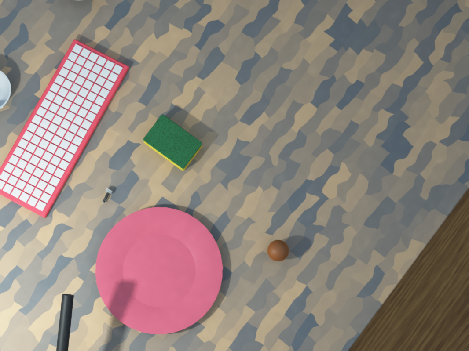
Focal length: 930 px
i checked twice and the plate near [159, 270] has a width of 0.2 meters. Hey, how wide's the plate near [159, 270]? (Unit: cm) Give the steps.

Real span ≈ 20.0 cm, as given
So the width is 20.0 cm.
